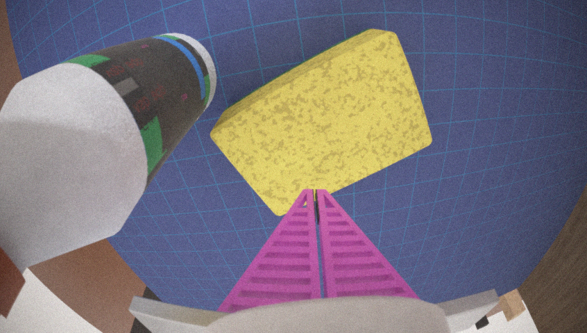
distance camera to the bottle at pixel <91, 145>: 5.1 cm
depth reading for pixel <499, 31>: 12.9 cm
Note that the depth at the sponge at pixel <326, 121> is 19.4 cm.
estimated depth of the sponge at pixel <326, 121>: 19.4 cm
